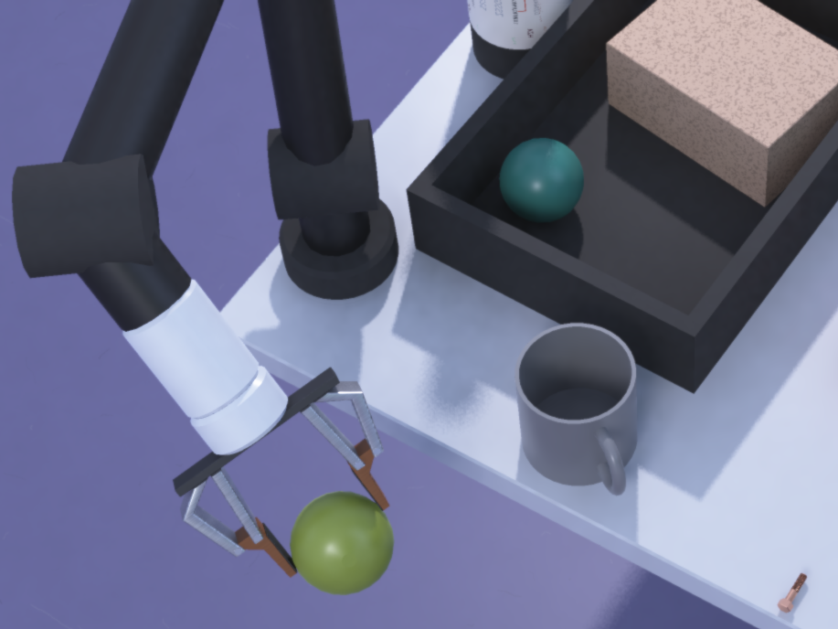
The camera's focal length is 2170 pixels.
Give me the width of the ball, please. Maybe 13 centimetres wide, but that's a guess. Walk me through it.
Distance from the camera ~ 169.6 cm
Endpoints: (500, 180), (583, 180)
Span in the image = 583 - 500 = 83 px
Actual span = distance from the camera * span in the image / focal length = 169.6 * 83 / 2170 = 6.5 cm
